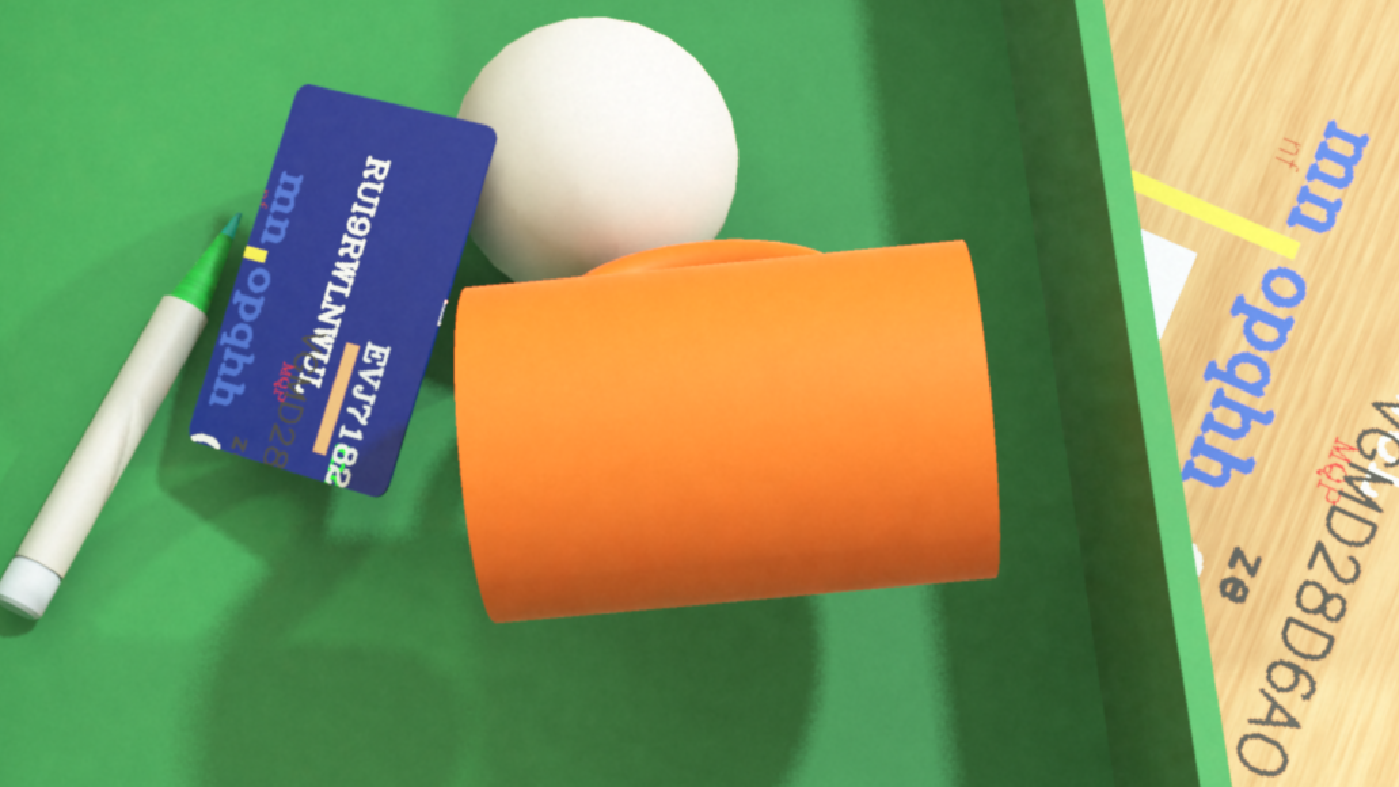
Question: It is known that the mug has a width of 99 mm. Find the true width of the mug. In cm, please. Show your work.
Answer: Actual size = 9.9 cm, as given
So the width is 9.9 cm.
